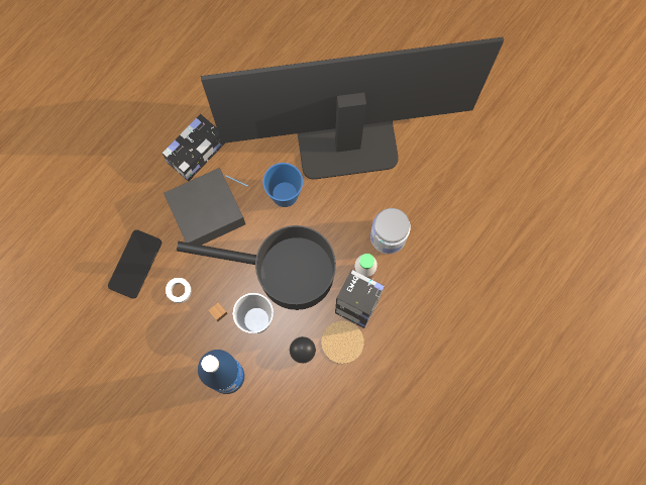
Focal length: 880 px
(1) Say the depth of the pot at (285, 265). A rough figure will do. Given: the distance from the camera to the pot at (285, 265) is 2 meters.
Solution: 2 meters
